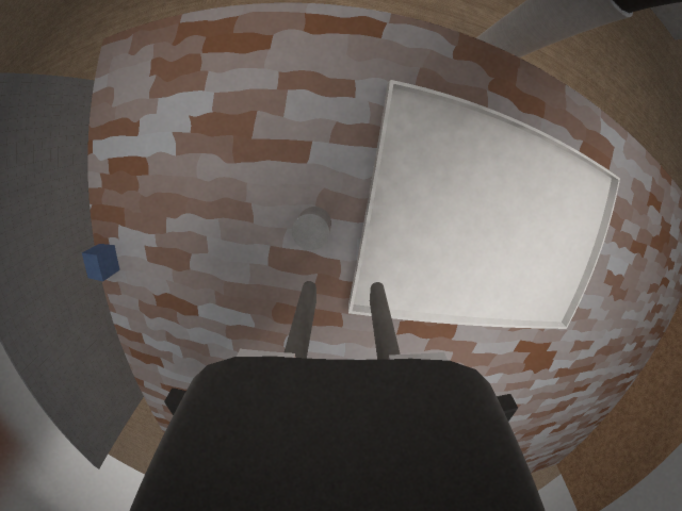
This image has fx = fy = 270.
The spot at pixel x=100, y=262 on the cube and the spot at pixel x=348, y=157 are 28cm apart.
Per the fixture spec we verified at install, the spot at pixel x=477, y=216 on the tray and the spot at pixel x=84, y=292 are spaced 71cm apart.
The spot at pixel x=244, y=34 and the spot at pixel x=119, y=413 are 88cm apart.
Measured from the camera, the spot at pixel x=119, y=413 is 47cm away.
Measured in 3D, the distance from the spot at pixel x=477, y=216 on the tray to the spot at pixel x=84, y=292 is 71cm.
